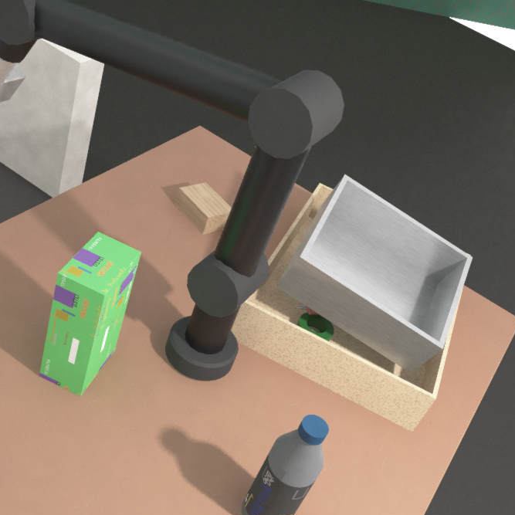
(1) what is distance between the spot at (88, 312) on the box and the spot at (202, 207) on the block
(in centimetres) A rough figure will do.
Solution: 46
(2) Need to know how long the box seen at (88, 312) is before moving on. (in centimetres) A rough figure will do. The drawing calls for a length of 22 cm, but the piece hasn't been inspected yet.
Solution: 20
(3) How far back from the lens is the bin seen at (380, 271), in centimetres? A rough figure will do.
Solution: 117
